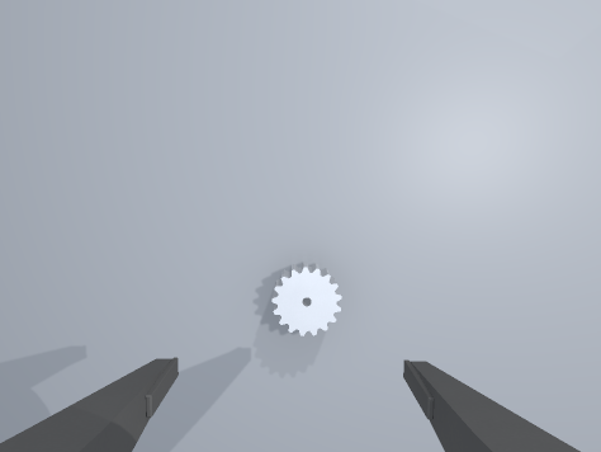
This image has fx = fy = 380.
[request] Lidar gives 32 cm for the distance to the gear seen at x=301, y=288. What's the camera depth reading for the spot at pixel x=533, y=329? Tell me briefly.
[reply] The depth is 35.5 cm.
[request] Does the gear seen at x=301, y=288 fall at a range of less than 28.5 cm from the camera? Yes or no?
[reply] No.
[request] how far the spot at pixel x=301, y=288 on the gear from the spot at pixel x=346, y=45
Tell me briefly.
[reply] It comes to 21.9 cm.
